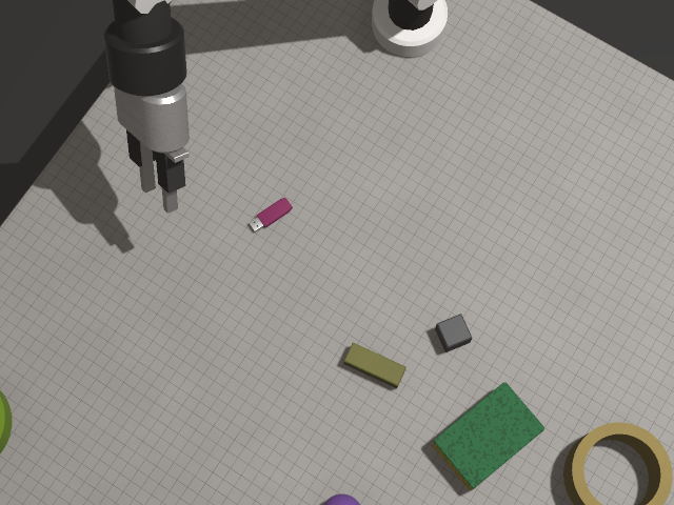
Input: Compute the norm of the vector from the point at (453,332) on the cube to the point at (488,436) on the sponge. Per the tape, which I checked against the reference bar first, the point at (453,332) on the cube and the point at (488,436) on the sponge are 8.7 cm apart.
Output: 8.7 cm
